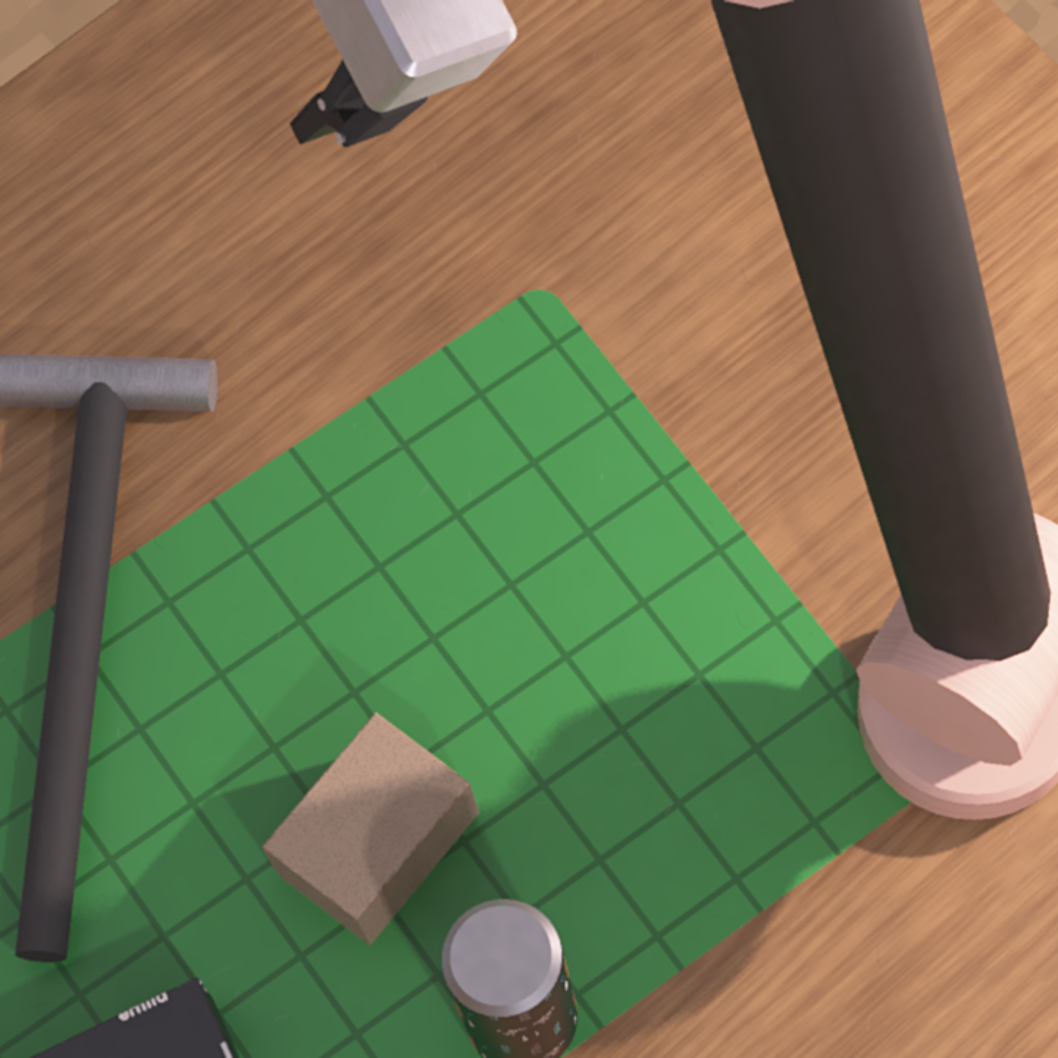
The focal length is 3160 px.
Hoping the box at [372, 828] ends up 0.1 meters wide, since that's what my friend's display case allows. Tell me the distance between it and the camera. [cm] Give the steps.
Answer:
Actual size ≈ 8.8 cm
Edge pixels: (313, 899), (431, 755)
Size in pixels = √((431 − 313)² + (899 − 755)²) = 186 px
Depth = focal length × actual size / size in pixels = 3160 × 8.8 / 186 = 149.5 cm
